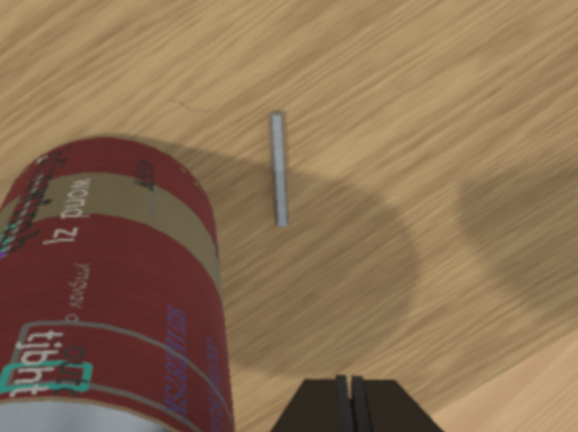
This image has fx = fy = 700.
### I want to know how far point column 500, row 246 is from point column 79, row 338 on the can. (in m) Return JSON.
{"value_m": 0.17}

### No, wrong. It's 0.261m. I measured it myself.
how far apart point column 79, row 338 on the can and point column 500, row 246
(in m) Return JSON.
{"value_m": 0.261}

